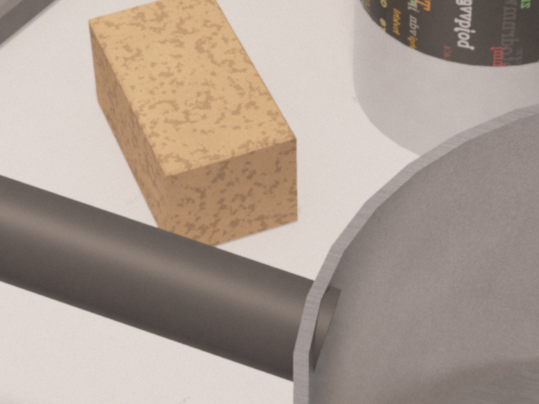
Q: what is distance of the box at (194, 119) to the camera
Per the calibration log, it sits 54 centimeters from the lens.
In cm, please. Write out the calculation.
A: Depth ≈ 54.0 cm (as stated)
No estimate is needed, so the answer is 54.0 cm.
